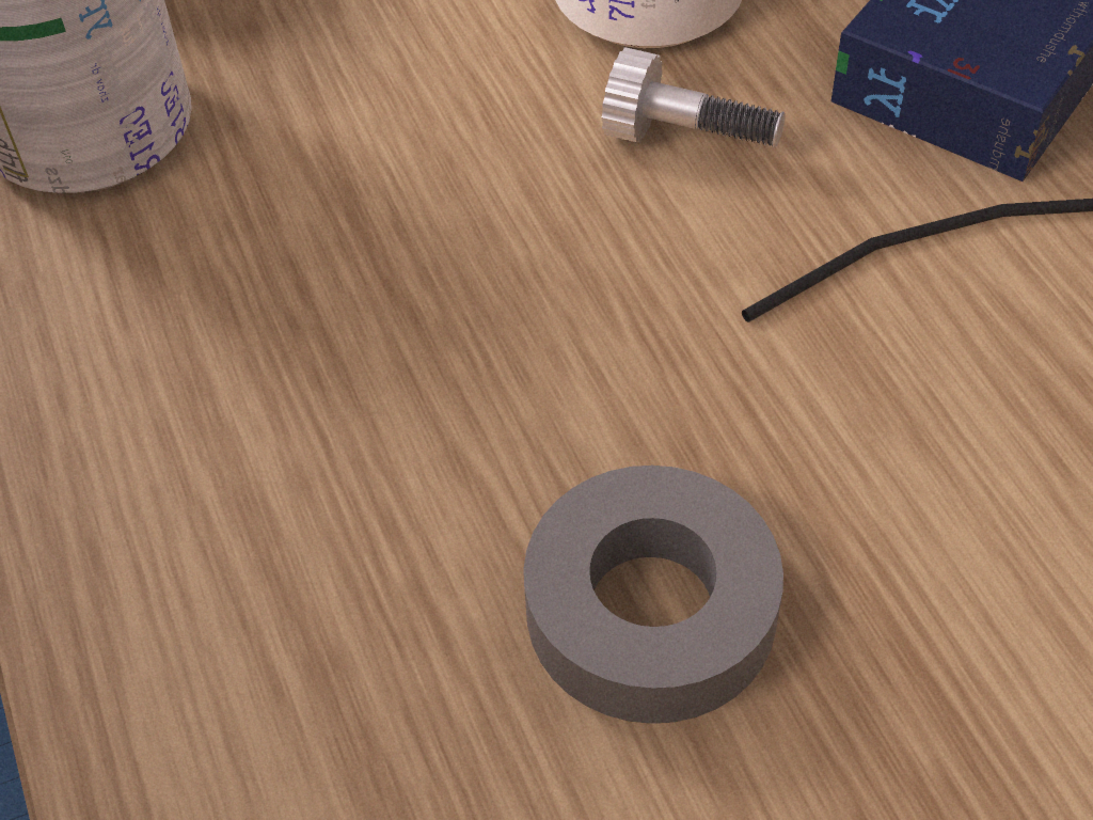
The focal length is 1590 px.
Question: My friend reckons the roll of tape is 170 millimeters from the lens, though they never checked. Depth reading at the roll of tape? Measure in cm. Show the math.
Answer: Actual size: about 6.4 cm
Opposite edges: (525, 594), (781, 594)
Apparent size = 781 - 525 = 256 px
Distance from the camera = focal length * actual size / apparent size = 1590 * 6.4 / 256 = 39.8 cm
